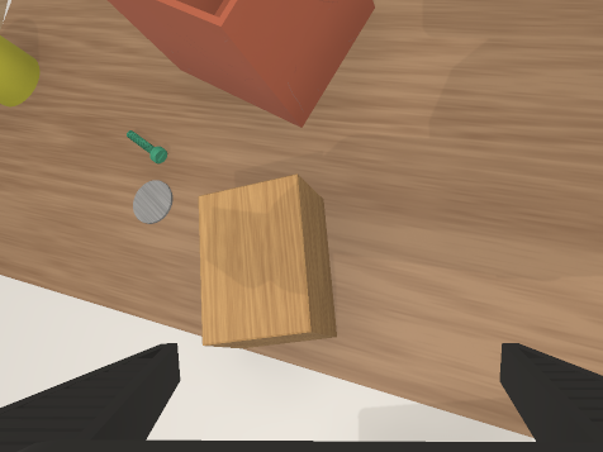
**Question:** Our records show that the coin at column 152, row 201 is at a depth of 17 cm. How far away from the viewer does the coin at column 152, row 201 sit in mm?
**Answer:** 170 mm

